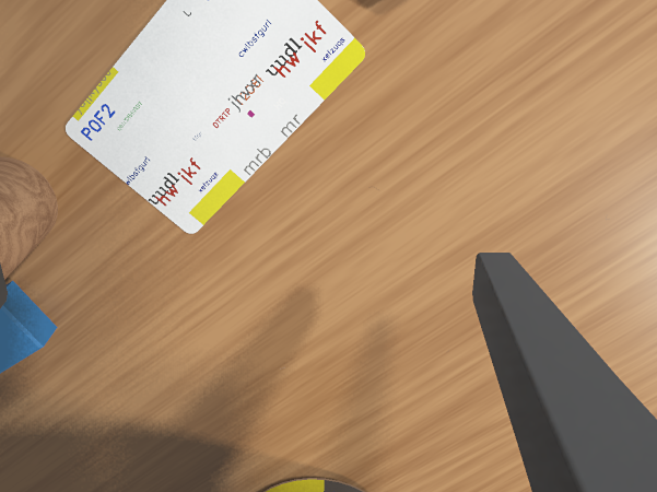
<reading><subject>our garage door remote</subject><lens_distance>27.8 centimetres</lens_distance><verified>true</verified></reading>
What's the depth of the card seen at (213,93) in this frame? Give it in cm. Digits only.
21.7
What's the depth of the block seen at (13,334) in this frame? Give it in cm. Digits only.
24.1
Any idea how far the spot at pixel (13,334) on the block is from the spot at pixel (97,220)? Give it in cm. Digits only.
5
